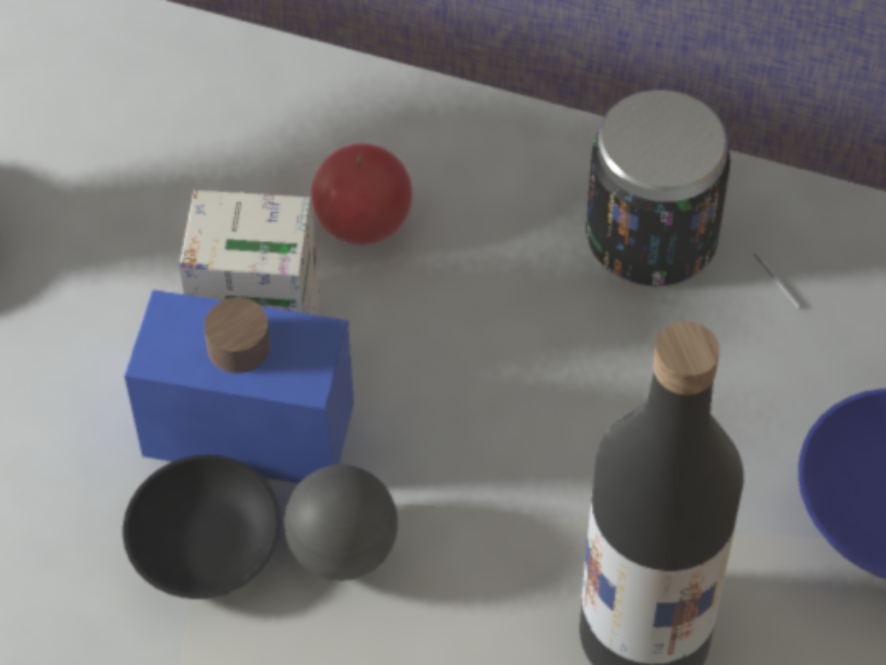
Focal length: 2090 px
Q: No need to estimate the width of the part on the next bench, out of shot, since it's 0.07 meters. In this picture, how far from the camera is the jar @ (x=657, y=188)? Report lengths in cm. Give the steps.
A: Physical span: about 8.5 cm
Edge pixels: (589, 182), (724, 193)
Span in pixels = sqrt((724 - 589)^2 + (193 - 182)^2) = 135 px
Distance from the camera = focal length * physical span / span in pixels = 2090 * 8.5 / 135 = 131.6 cm
